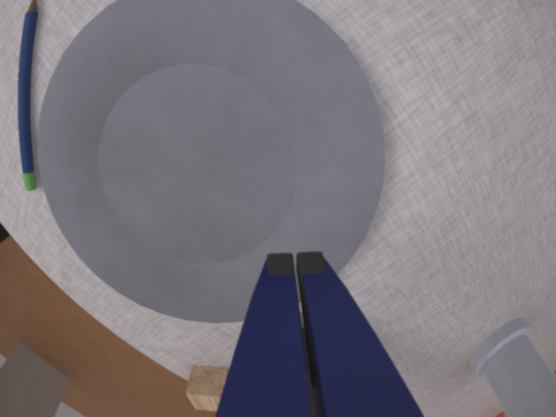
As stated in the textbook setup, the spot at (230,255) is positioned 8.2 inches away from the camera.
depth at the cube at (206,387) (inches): 10
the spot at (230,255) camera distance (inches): 8.2
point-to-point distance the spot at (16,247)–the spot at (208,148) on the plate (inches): 102.3
